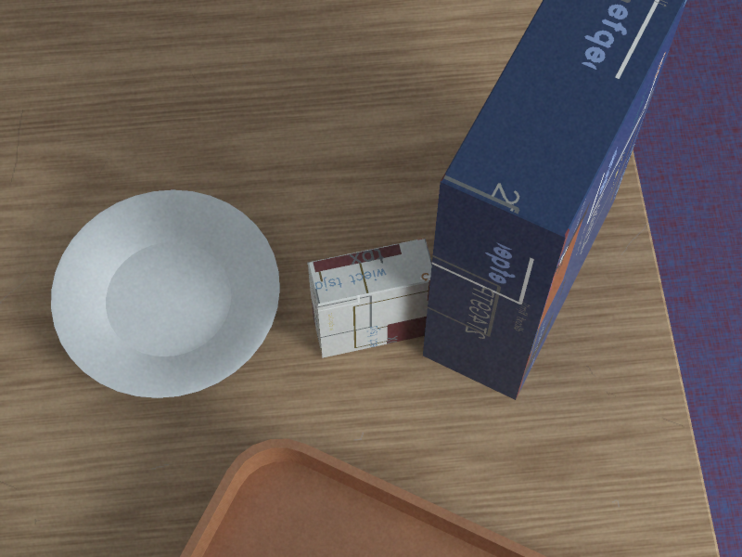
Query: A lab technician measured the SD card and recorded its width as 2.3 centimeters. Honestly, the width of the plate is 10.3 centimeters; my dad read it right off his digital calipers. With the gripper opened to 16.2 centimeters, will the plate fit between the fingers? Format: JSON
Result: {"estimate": true}
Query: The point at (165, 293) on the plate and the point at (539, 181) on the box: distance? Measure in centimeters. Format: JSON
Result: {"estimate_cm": 22.1}
